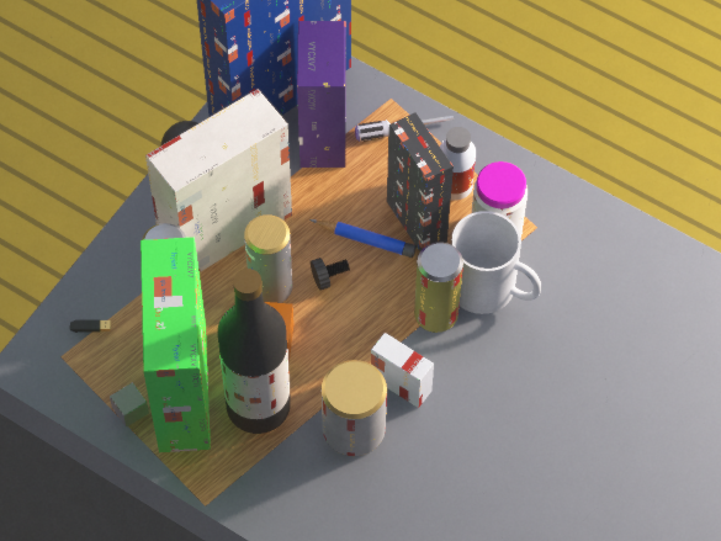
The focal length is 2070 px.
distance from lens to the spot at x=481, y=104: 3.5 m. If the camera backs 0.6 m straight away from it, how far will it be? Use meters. 4.1 m
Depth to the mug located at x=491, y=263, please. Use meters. 2.6 m
